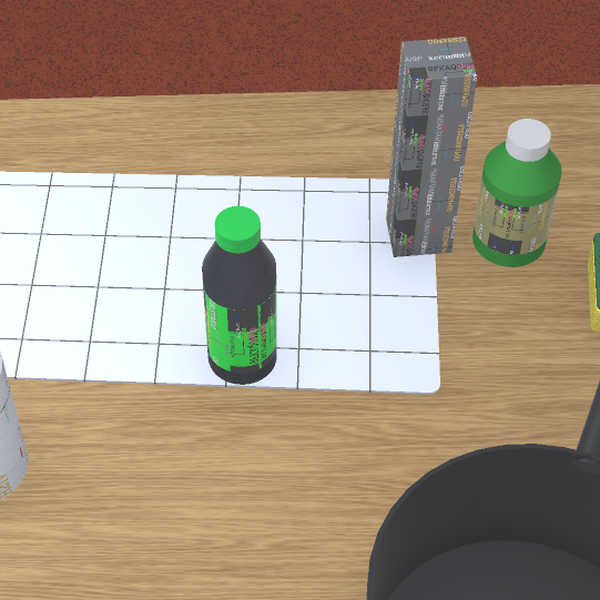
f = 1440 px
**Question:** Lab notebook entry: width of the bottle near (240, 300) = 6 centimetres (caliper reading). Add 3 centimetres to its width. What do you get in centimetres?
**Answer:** 9 centimetres

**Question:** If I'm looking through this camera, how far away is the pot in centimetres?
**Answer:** around 115.6 centimetres

